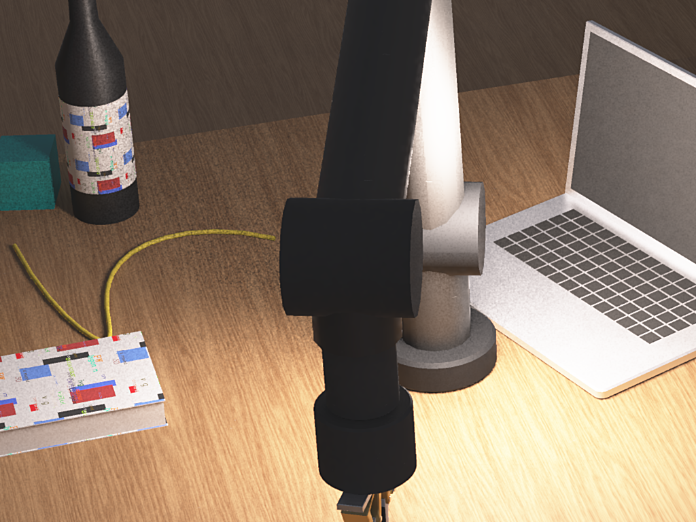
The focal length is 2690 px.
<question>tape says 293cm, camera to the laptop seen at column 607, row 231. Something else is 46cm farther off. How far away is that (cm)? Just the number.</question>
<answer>339</answer>
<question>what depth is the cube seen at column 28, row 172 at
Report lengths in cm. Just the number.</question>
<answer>304</answer>
